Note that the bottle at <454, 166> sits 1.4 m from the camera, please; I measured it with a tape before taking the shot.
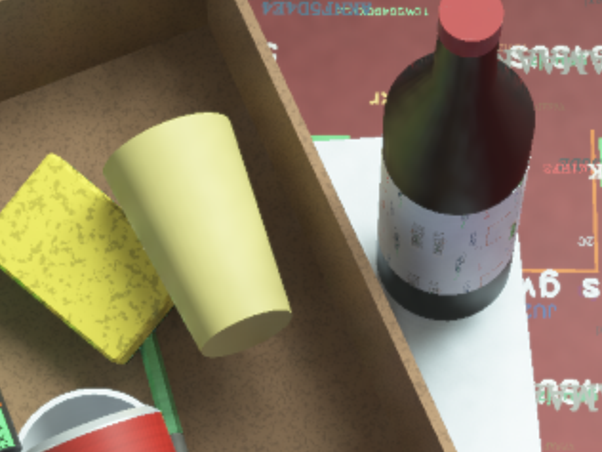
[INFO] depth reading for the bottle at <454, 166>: 1.4 m
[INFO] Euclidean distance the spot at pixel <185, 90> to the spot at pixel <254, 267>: 0.19 m
